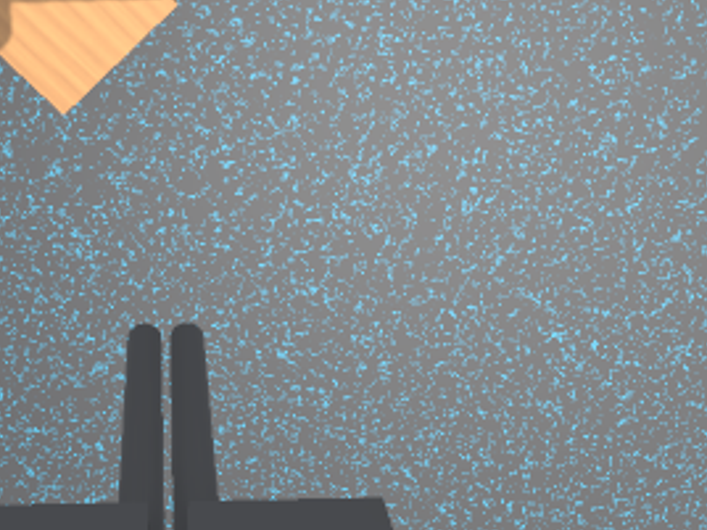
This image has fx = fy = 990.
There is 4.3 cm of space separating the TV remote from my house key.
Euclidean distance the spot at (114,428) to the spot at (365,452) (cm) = 6.3
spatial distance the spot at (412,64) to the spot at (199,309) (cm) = 7.4
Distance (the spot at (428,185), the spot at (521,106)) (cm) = 2.7
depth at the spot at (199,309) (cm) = 23.1
